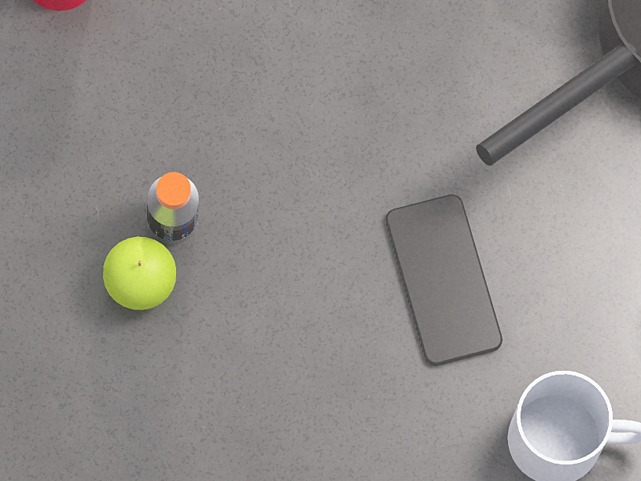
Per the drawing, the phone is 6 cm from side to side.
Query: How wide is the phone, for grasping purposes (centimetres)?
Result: 6 centimeters
